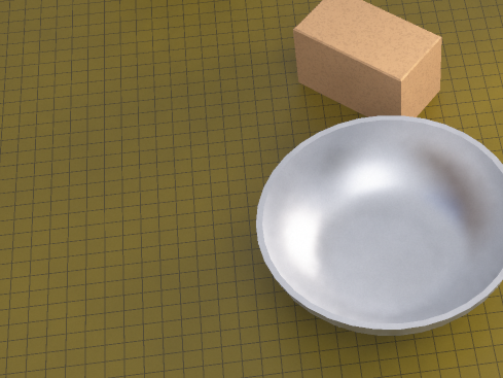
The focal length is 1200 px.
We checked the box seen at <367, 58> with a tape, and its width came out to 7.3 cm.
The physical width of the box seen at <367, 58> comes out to 7.3 cm.
